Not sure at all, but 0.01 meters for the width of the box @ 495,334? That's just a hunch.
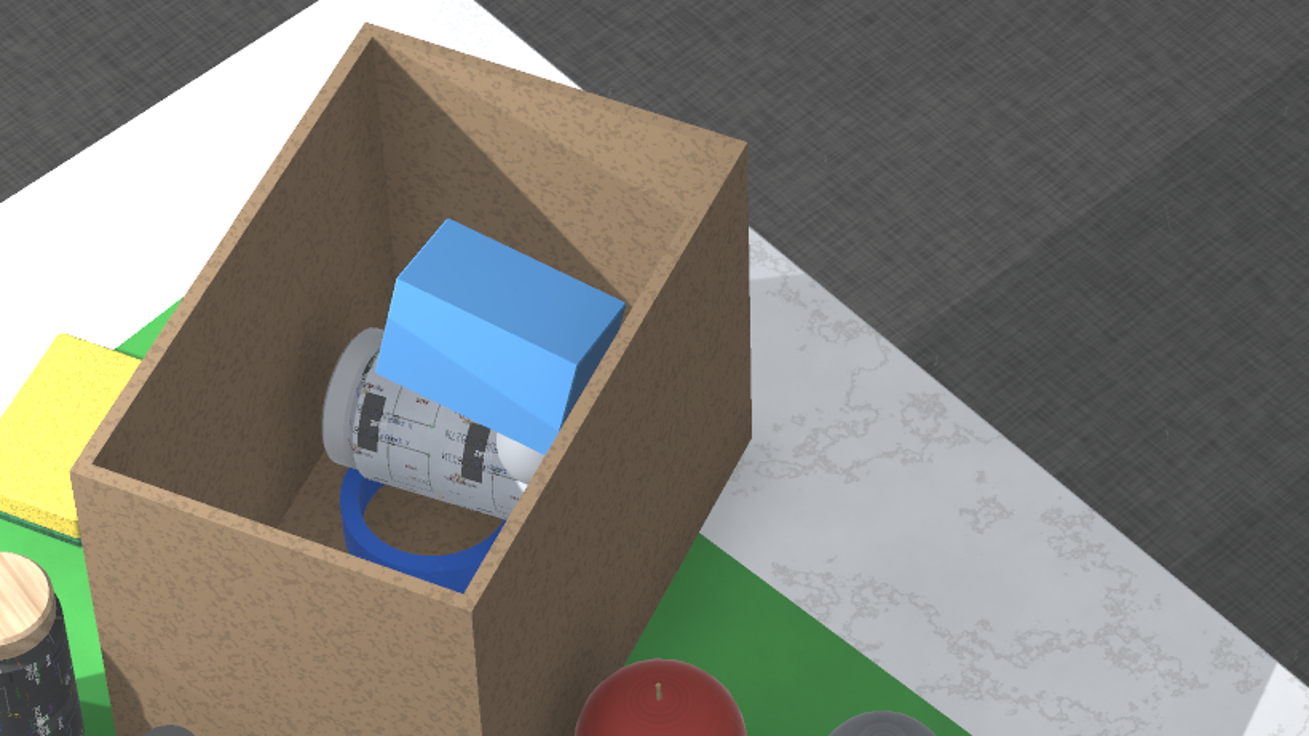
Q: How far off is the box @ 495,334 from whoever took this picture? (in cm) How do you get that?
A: Real size ~ 10.0 cm
Opposite edges: (394, 286), (588, 380)
Size in pixels = sqrt((588 - 394)**2 + (380 - 286)**2) = 216 px
Focal length ~ 5220 px
Distance = focal length * real size / size in pixels = 5220 * 10.0 / 216 = 241.7 cm
